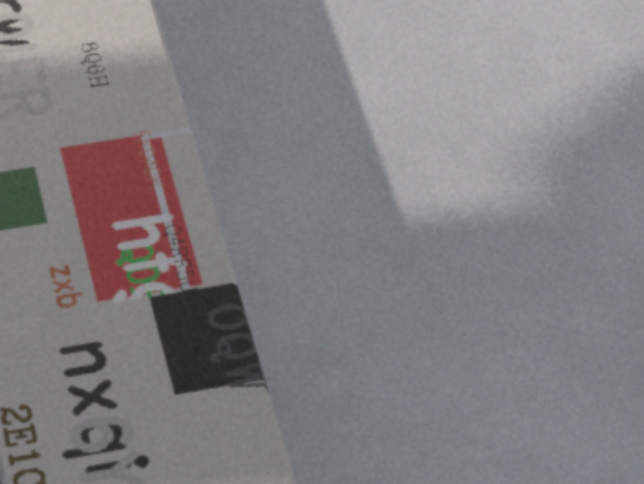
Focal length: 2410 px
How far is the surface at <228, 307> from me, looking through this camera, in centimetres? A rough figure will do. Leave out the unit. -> 40
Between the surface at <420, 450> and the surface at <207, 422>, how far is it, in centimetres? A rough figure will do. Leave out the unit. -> 6
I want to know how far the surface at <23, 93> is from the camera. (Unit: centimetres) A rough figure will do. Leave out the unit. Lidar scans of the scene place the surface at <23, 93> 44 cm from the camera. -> 44
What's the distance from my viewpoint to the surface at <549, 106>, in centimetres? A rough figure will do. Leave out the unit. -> 49
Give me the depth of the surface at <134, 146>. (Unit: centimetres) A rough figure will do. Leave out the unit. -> 43
